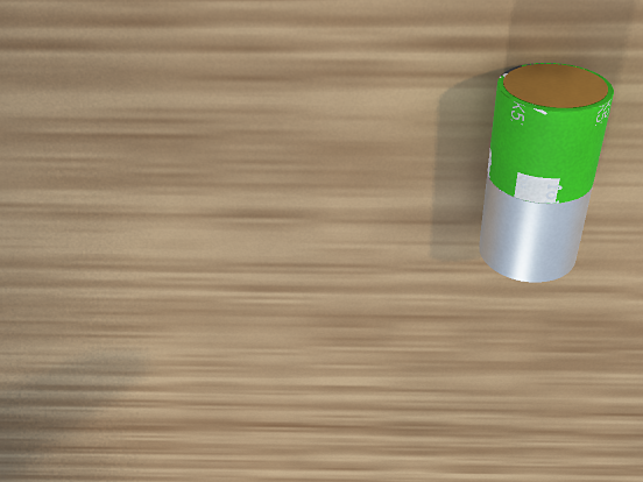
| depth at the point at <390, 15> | 0.16 m. |
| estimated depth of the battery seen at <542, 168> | 0.15 m. |
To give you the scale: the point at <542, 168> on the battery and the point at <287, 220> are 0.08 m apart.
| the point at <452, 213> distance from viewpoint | 0.2 m. |
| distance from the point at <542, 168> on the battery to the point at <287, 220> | 0.08 m. |
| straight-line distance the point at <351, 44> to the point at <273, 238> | 0.07 m. |
